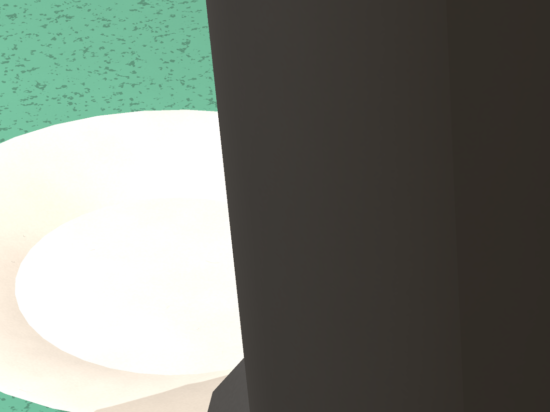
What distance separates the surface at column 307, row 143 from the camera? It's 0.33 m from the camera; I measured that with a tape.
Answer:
0.33 m
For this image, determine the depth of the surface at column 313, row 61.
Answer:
Approx. 0.321 m
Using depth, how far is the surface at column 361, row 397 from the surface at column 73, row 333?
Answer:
Approx. 0.32 m
